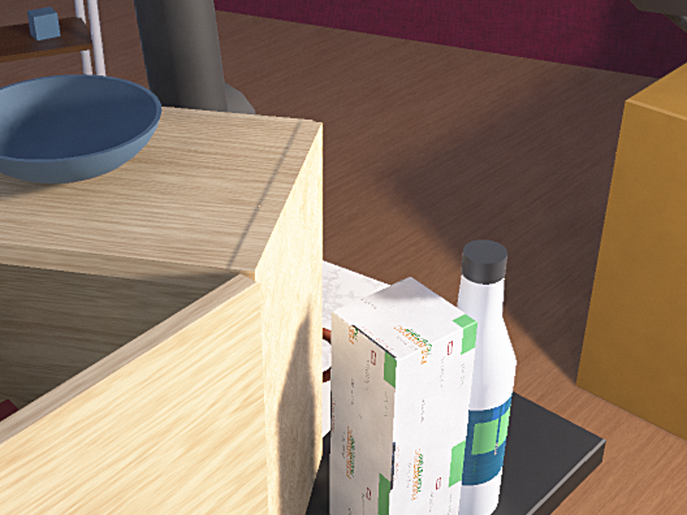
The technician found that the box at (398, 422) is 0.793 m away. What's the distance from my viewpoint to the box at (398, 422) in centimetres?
79.3
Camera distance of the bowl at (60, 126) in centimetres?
79.3
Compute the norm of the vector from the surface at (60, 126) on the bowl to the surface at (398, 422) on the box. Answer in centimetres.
33.5
